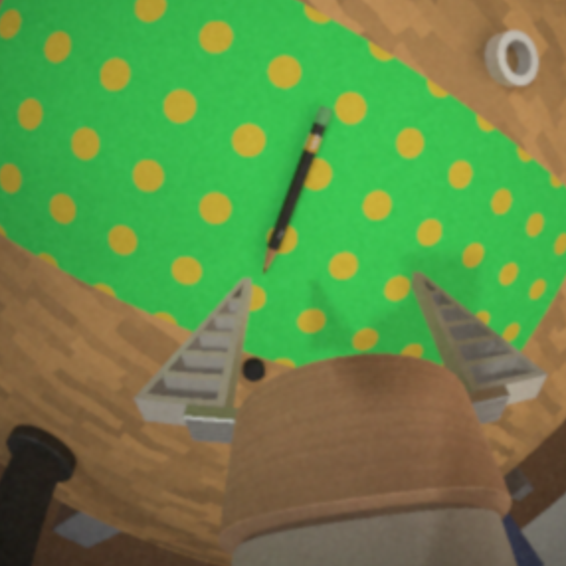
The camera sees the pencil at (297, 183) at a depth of 266 mm.
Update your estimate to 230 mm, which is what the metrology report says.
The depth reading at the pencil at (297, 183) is 230 mm.
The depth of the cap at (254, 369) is 288 mm.
